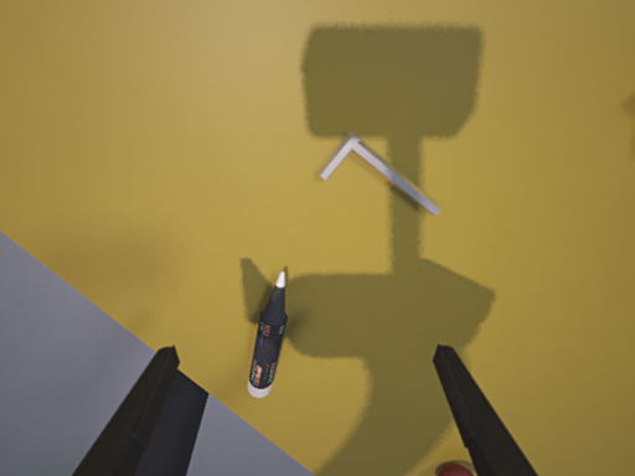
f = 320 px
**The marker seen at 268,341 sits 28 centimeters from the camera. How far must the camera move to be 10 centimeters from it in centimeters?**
18 centimeters

